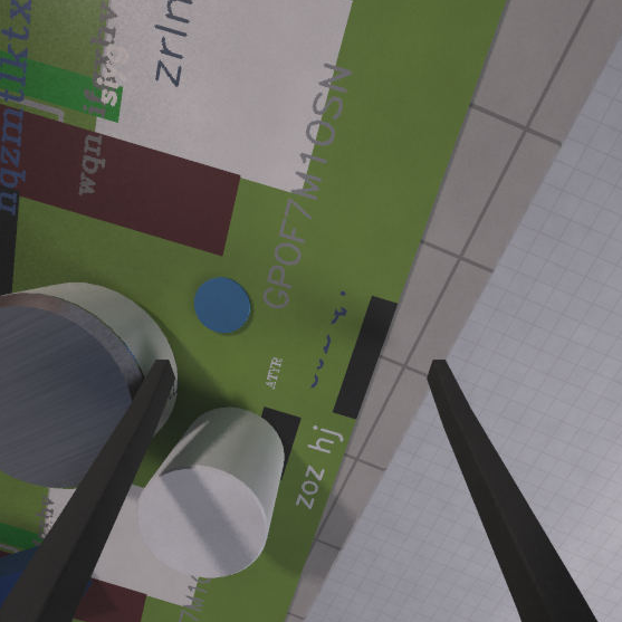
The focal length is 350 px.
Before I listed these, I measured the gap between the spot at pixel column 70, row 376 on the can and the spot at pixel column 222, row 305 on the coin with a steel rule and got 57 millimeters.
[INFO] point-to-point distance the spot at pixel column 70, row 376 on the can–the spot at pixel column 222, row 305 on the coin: 57 millimeters
